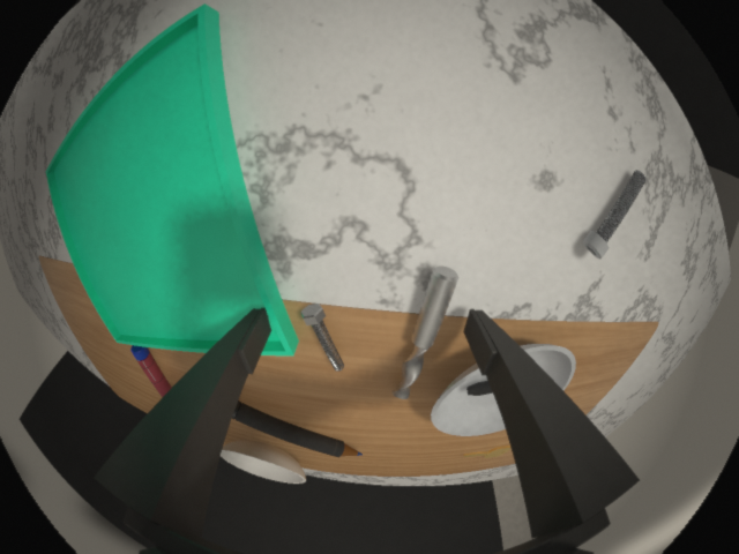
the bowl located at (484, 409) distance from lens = 0.14 m
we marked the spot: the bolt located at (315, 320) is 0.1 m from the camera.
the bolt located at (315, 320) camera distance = 0.1 m
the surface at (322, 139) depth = 0.07 m
